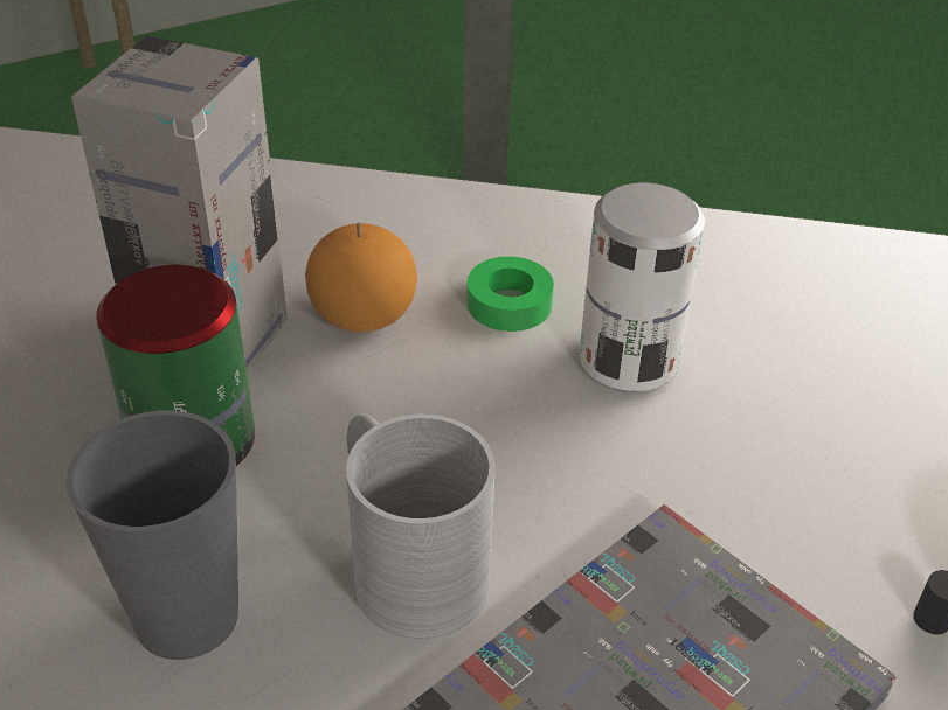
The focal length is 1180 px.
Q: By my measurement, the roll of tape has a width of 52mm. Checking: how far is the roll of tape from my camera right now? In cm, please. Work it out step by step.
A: True size = 5.2 cm, as given
Edge pixels: (466, 290), (552, 297)
Apparent size = √((552 - 466)² + (297 - 290)²) = 86 px
Depth = focal length · true size / apparent size = 1180 · 5.2 / 86 = 71.3 cm
